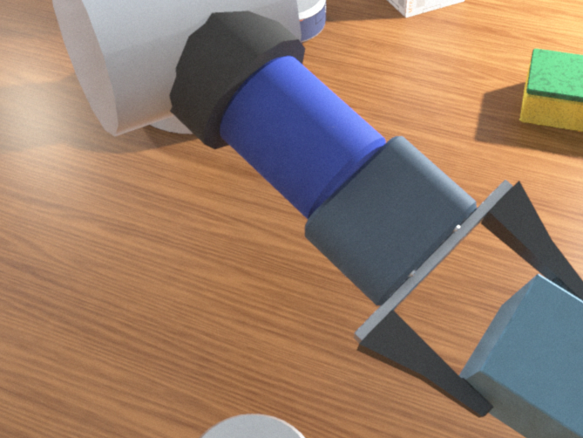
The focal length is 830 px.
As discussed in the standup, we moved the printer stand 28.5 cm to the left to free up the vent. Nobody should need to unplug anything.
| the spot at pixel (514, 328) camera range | 39.3 cm |
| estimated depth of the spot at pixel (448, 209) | 43.5 cm |
